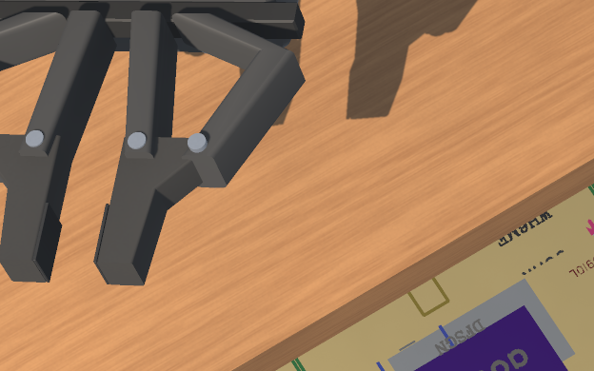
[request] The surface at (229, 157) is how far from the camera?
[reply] About 706 mm from the camera.
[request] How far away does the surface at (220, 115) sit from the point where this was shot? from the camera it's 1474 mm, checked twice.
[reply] The answer is 1474 mm.
